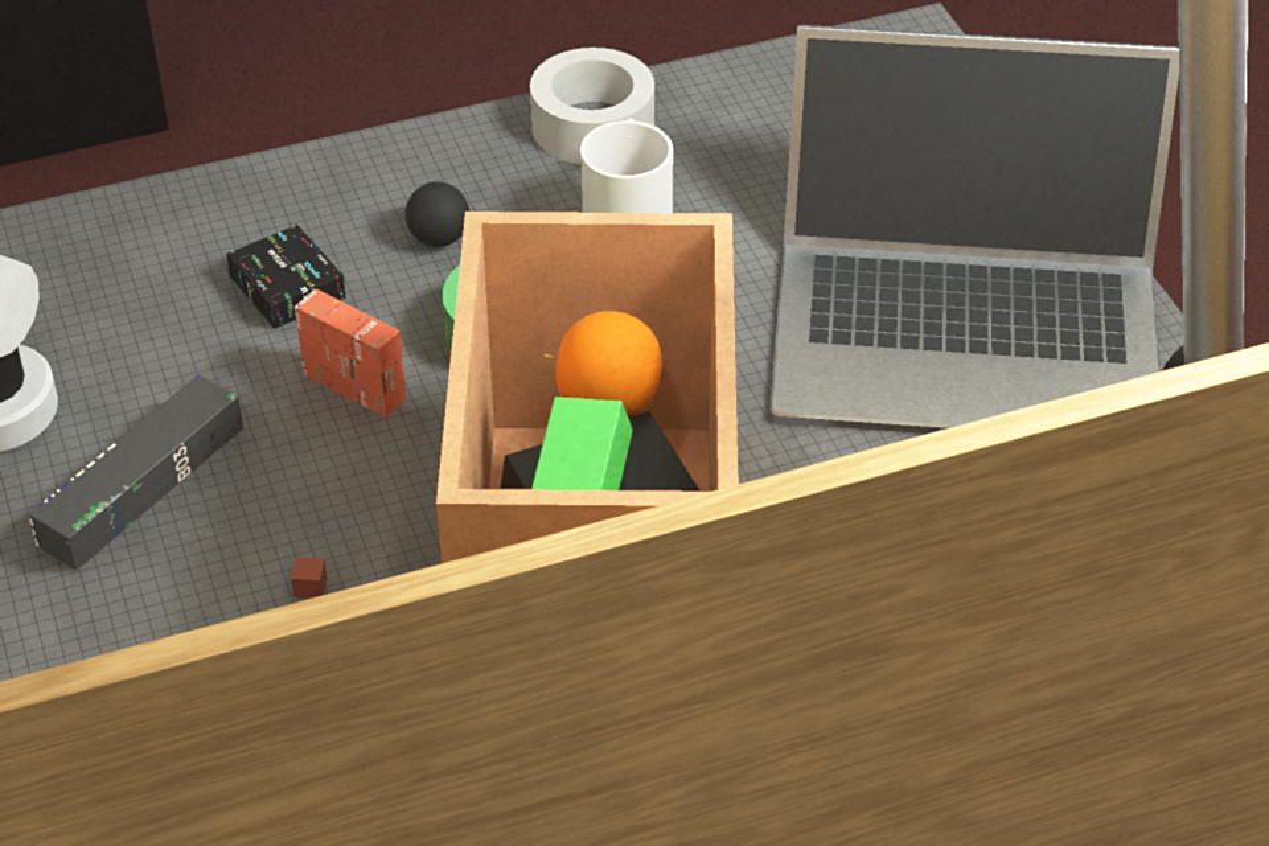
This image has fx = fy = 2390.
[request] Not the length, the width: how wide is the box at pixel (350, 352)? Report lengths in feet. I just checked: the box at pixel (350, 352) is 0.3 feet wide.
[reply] Using the given value, 0.3 feet.
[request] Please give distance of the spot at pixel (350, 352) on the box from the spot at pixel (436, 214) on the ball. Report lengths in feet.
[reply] 0.6 feet
